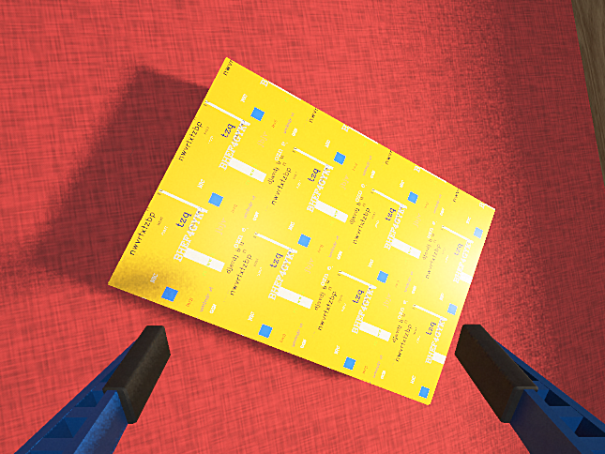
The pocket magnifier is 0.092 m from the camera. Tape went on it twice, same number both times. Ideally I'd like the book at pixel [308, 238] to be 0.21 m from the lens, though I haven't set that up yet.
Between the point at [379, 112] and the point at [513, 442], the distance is 0.282 m.
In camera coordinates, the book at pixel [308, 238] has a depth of 0.153 m.
